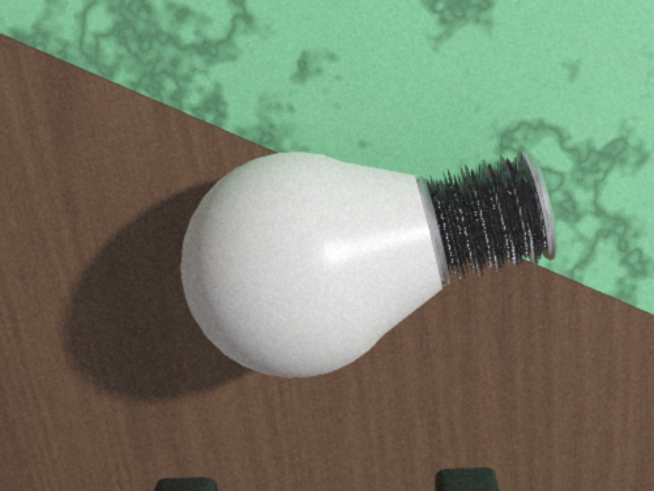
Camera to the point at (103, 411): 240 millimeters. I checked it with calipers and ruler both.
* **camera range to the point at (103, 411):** 240 millimeters
